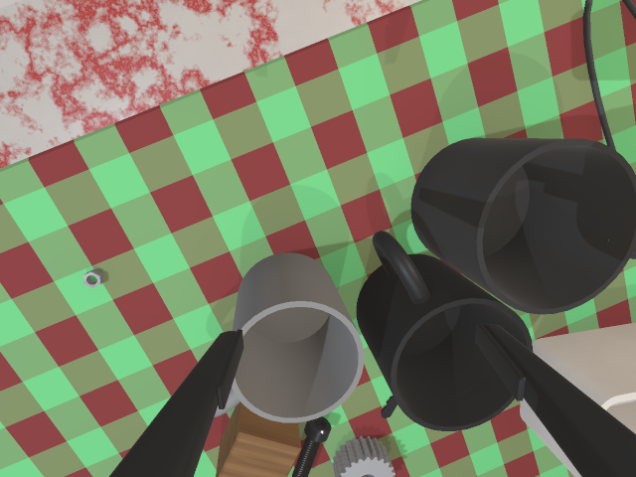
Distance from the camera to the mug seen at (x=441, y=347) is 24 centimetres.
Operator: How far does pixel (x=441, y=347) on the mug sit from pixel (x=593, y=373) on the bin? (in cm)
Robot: approx. 8.3 centimetres
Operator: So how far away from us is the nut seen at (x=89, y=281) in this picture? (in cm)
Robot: approx. 20.6 centimetres
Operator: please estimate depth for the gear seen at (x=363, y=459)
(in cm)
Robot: approx. 24.2 centimetres
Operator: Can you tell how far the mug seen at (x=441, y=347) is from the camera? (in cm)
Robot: 24 centimetres
